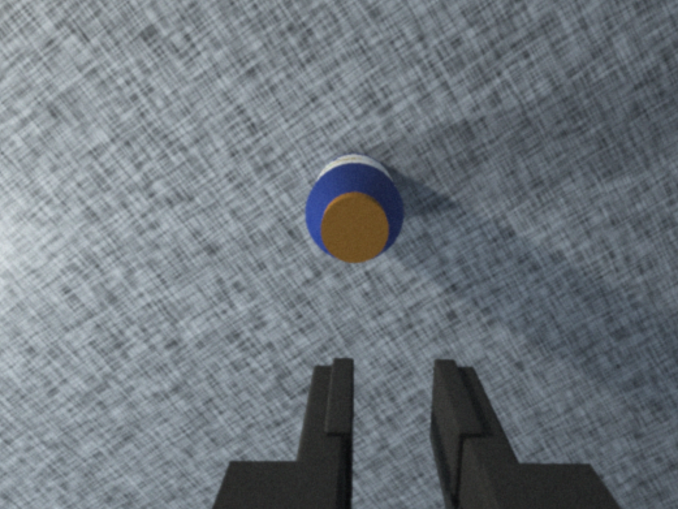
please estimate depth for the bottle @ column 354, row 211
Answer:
21.1 cm
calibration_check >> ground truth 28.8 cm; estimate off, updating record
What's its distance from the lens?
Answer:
28.8 cm
